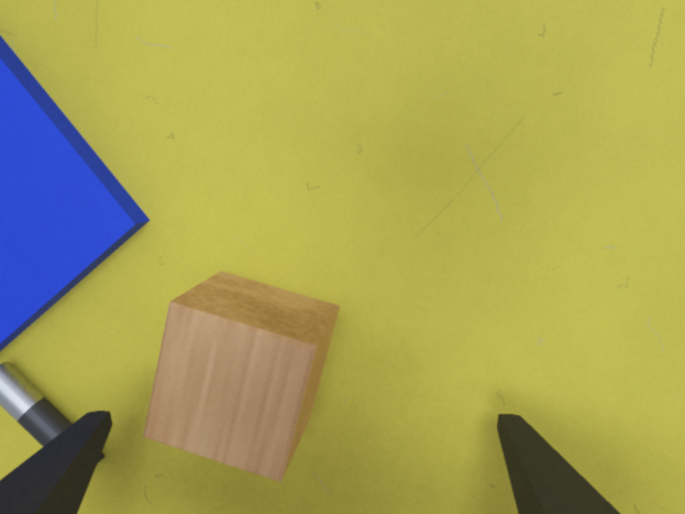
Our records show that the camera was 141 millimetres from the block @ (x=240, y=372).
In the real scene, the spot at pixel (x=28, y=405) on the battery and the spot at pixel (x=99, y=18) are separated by 119 millimetres, point to point.
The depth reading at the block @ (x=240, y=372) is 141 millimetres.
